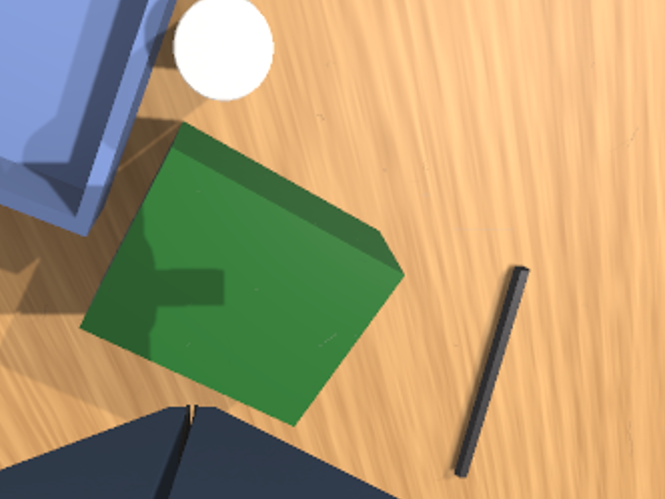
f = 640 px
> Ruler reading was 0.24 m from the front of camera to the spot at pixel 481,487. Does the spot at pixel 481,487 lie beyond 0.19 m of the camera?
yes
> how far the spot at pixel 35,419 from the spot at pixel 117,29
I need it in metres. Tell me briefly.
I get 0.13 m.
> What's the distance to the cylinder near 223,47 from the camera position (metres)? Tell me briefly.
The depth is 0.13 m.
